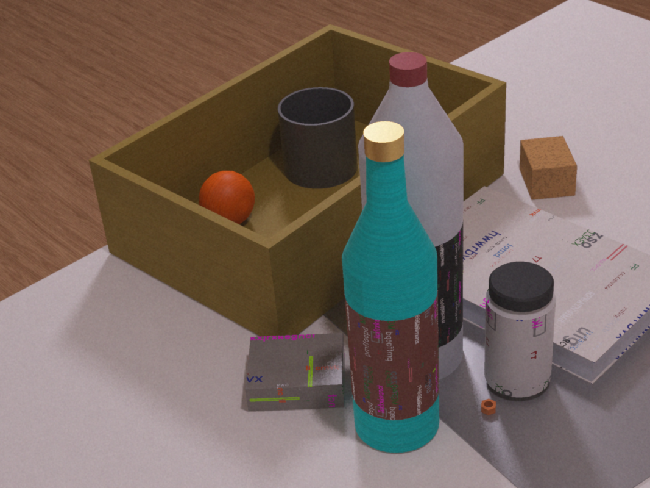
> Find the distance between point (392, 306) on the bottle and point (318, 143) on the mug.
About 433 millimeters.
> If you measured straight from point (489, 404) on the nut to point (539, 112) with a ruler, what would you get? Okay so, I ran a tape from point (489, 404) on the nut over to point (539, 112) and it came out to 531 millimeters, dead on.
531 millimeters.
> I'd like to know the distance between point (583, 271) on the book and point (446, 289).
About 198 millimeters.
